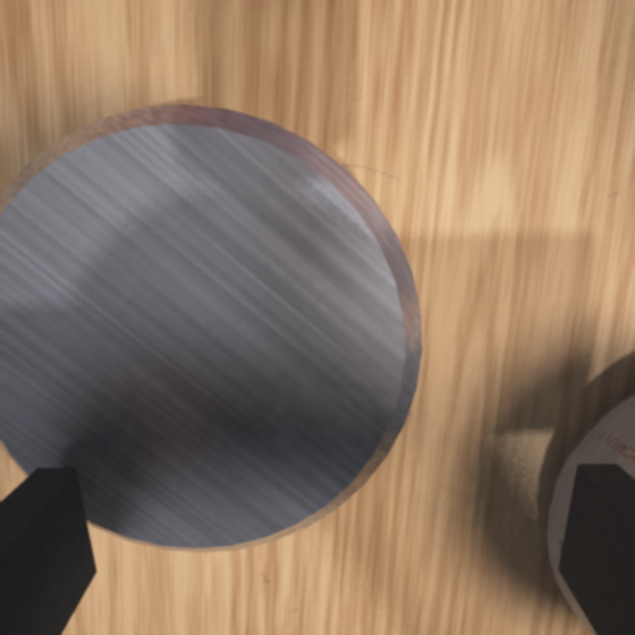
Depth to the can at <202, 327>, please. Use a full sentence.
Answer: Along the camera's viewing axis, the can at <202, 327> is 81 millimeters out.
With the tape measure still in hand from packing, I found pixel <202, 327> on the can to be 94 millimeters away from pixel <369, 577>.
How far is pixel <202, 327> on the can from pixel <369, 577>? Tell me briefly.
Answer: Straight-line distance, pixel <202, 327> on the can to pixel <369, 577>: 94 millimeters.
